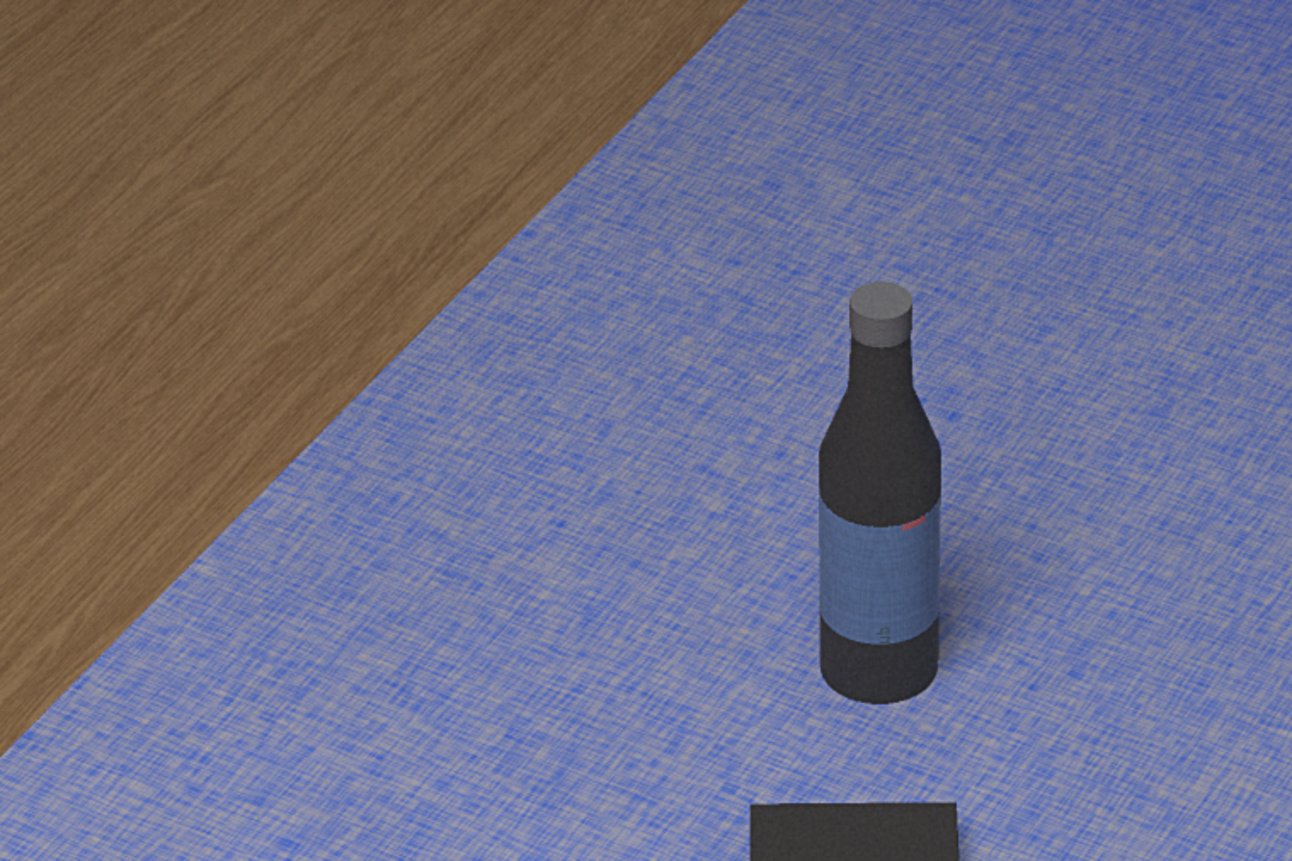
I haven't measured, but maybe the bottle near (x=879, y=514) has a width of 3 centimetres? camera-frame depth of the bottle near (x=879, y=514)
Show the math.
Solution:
True span ~ 5.9 cm
Opposite edges: (819, 492), (940, 492)
Span in the image = 940 - 819 = 121 px
Focal length ~ 5420 px
Distance = focal length * true span / span in the image = 5420 * 5.9 / 121 = 264.3 cm
